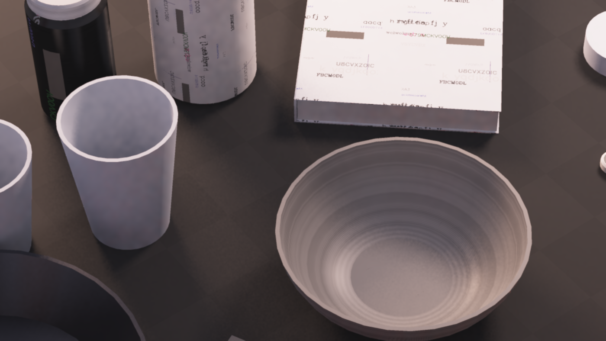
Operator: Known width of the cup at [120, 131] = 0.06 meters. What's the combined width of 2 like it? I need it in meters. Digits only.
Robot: 0.12
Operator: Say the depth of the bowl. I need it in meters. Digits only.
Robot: 0.99
